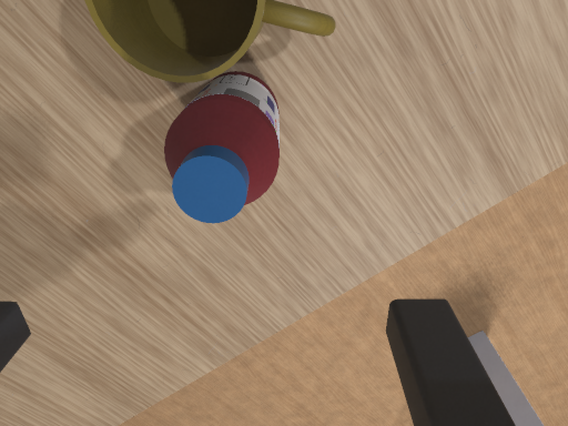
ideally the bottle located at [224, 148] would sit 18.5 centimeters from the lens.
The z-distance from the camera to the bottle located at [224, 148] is 15.8 centimeters.
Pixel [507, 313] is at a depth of 153.7 centimeters.
